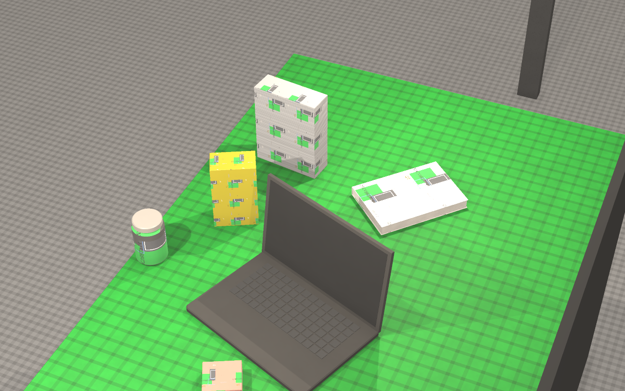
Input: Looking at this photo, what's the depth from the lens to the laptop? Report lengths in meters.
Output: The laptop sits about 2.2 m away.
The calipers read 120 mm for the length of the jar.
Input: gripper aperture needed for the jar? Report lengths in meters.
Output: 0.07 m
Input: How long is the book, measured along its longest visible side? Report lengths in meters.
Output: 0.22 m end to end.
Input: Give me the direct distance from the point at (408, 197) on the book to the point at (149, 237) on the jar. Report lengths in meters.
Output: Straight line: 0.59 m.
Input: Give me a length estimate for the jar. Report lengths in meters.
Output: It's 0.12 m long.
